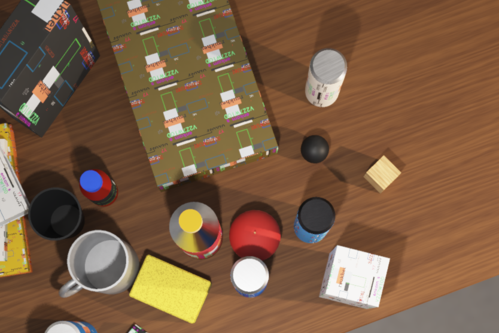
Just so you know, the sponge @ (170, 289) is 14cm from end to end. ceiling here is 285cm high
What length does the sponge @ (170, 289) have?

14cm

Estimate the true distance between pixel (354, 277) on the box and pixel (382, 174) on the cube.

26cm

